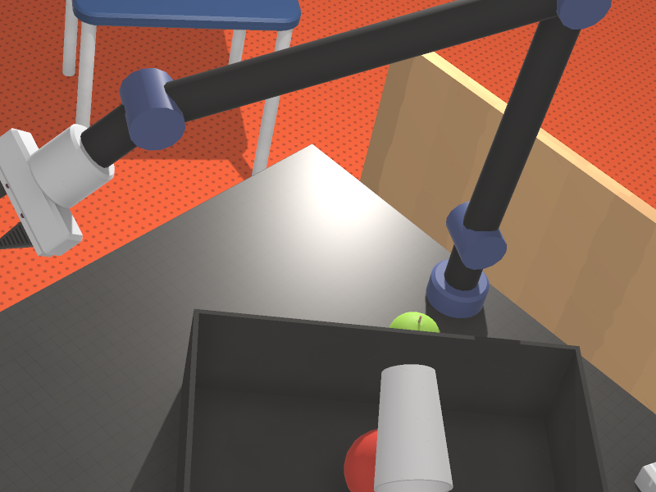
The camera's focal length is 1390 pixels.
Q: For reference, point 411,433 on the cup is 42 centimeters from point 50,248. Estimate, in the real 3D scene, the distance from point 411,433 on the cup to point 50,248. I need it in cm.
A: 42
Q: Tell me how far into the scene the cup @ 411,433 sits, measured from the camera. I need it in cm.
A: 143
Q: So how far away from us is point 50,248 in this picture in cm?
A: 145
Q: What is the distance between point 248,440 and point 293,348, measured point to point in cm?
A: 12
